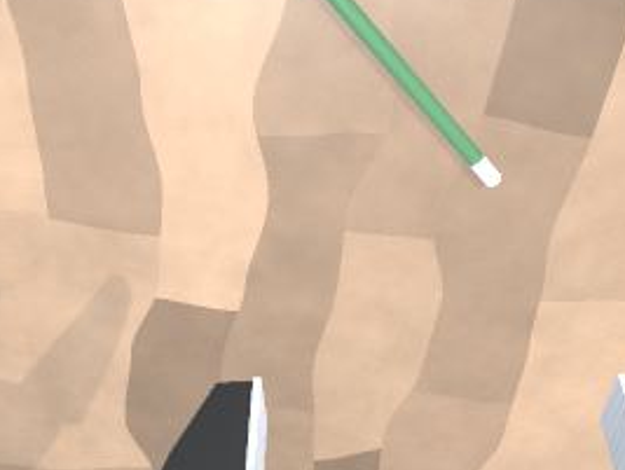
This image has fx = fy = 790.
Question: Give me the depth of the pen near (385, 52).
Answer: 29.3 centimetres

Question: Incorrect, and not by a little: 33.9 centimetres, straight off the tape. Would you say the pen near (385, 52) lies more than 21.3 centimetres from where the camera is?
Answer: yep

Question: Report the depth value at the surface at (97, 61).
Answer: 34.7 centimetres

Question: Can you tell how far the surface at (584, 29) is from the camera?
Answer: 34.4 centimetres

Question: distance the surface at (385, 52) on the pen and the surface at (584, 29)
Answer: 8.9 centimetres

